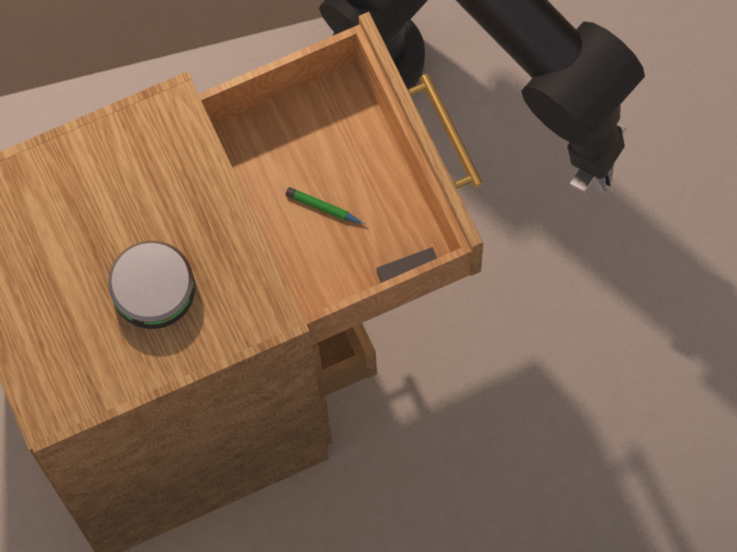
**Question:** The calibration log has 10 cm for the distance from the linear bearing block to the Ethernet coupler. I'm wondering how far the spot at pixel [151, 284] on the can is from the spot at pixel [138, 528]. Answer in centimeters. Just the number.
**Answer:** 56

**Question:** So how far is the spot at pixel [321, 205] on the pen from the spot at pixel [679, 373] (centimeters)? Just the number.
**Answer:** 64

